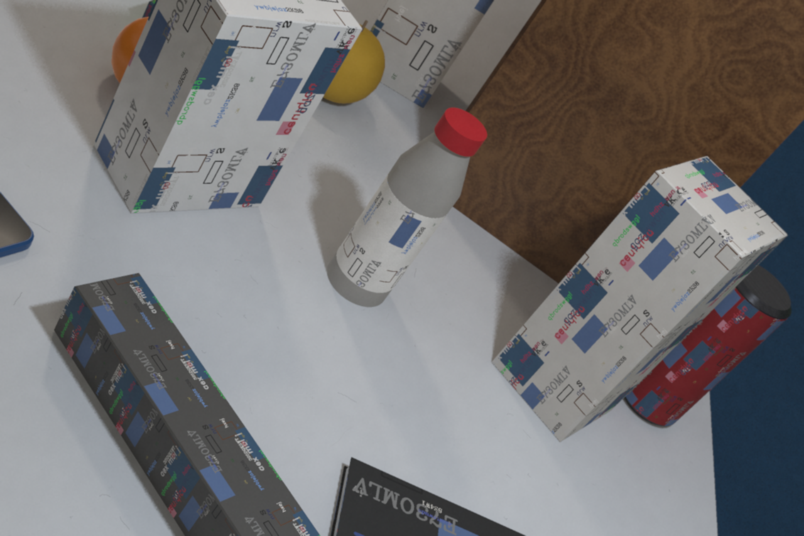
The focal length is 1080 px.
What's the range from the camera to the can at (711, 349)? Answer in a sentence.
The depth at the can at (711, 349) is 75.1cm.
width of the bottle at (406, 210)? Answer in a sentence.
The true width of the bottle at (406, 210) is 4.4cm.
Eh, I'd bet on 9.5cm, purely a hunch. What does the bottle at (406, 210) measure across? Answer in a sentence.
The physical width of the bottle at (406, 210) comes out to 4.4cm.
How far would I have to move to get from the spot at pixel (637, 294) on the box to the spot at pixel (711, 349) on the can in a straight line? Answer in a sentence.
A string stretched from the spot at pixel (637, 294) on the box to the spot at pixel (711, 349) on the can would measure 11cm.
